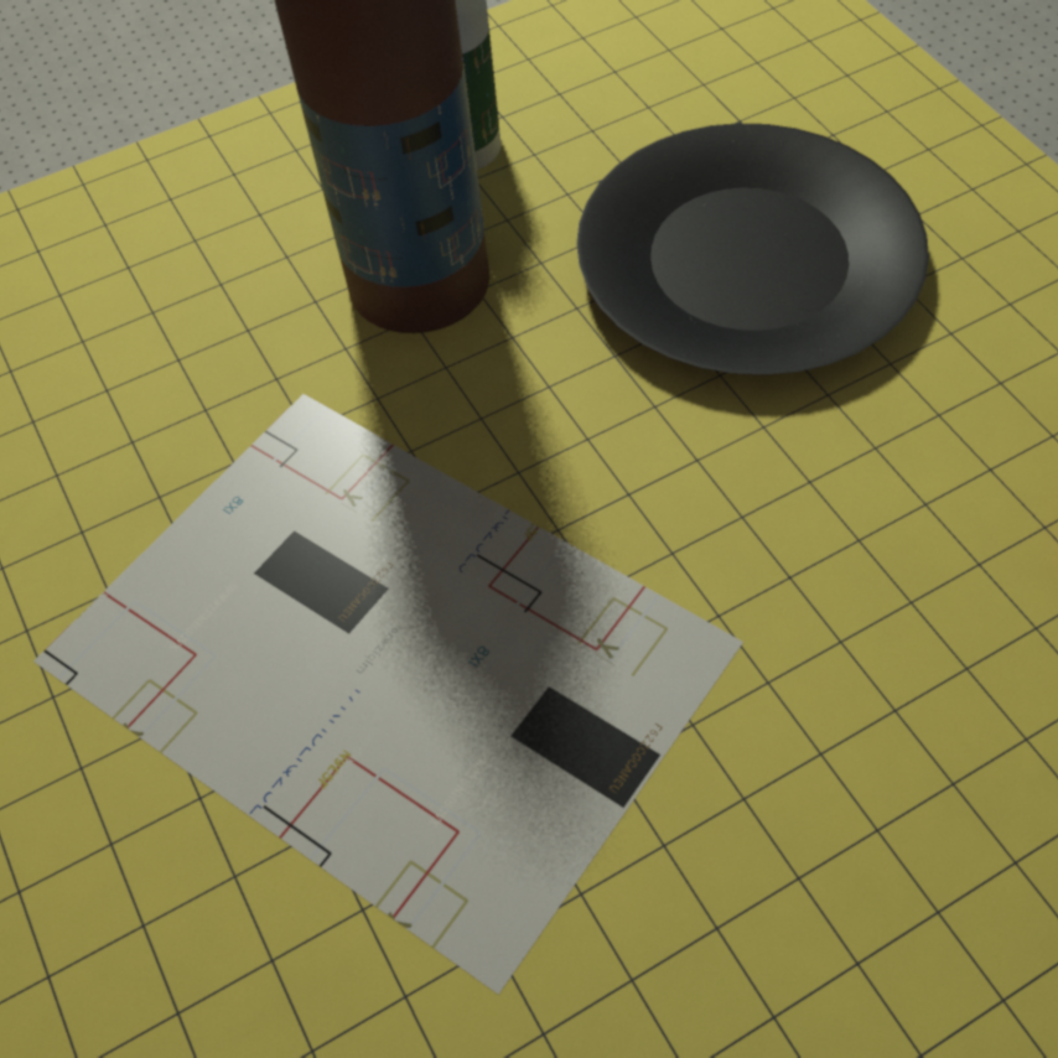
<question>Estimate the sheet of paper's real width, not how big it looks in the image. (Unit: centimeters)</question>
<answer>20.8</answer>
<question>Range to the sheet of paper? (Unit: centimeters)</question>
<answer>66.4</answer>
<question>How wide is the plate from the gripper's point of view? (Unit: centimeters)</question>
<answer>21.1</answer>
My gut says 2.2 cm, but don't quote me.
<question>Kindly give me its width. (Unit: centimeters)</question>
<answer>21.1</answer>
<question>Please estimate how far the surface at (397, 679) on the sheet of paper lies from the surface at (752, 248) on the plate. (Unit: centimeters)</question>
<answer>35.4</answer>
